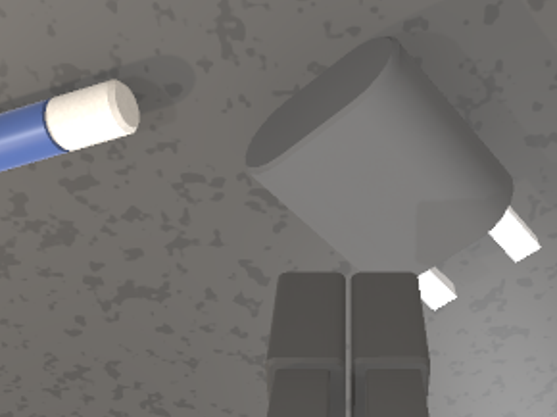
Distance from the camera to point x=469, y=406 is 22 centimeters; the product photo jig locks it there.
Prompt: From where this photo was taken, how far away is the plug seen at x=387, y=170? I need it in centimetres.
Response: Around 13.2 centimeters.

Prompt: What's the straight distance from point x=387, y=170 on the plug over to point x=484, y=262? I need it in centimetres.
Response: Around 6.5 centimeters.

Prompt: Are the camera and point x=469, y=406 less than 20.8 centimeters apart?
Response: No.

